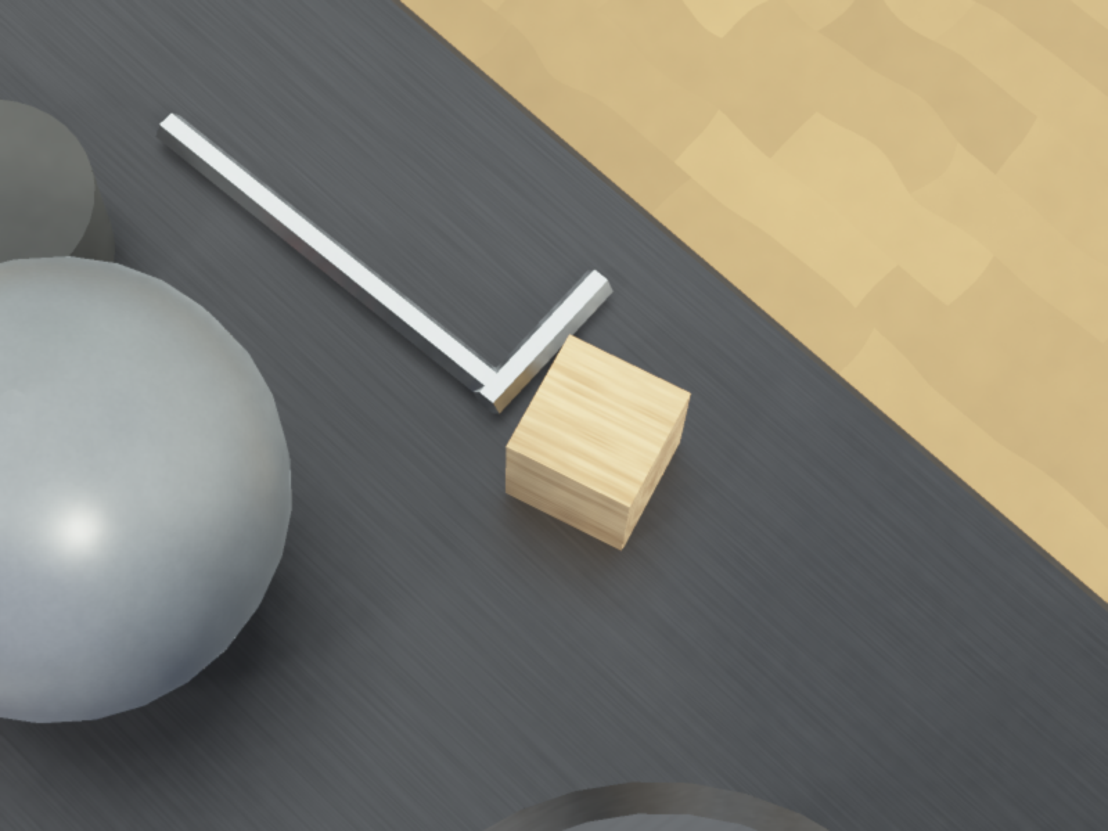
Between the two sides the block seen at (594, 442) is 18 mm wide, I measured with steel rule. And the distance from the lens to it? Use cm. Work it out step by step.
True size = 1.8 cm, as given
Endpoints: (528, 408), (661, 475)
Size in the image = √((661 - 528)² + (475 - 408)²) = 149 px
Focal length ≈ 2250 px
Depth = focal length · true size / size in the image = 2250 · 1.8 / 149 = 27.2 cm
